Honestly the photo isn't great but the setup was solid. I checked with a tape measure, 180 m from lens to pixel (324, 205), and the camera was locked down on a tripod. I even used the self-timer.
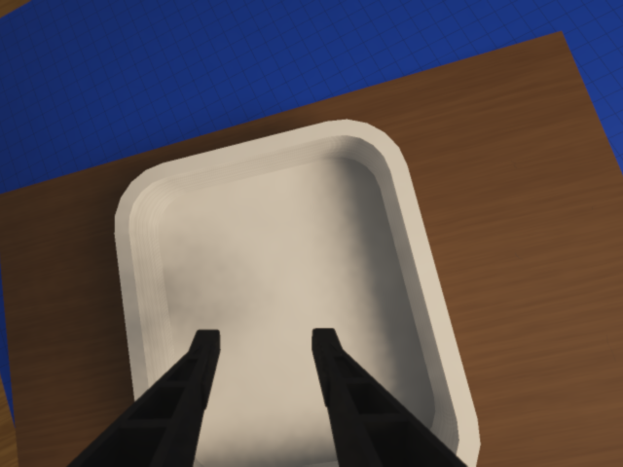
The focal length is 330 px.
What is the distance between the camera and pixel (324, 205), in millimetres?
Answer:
That 180 m doesn't fit this picture. I'd estimate 178 millimeters.
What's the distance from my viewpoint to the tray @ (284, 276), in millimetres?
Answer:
174 millimeters
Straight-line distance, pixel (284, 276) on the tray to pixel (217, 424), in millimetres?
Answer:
84 millimeters
